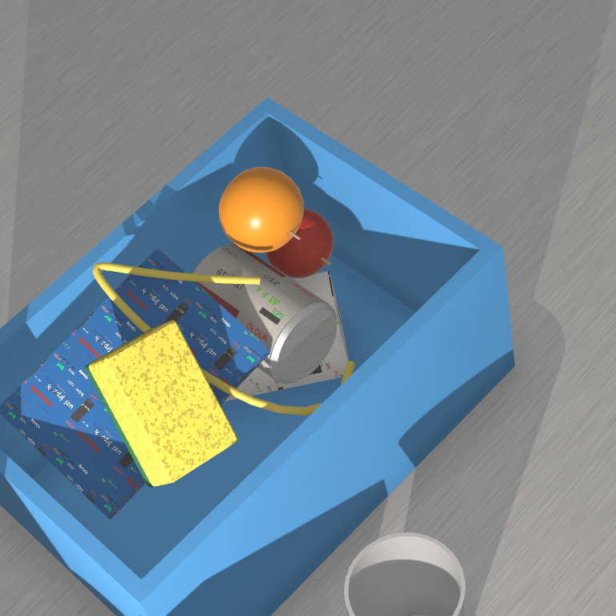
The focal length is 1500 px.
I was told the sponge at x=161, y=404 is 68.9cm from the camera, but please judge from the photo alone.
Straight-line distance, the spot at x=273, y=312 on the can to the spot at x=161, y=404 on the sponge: 13.2cm.
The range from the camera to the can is 116.7cm.
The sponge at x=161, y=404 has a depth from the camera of 108.5cm.
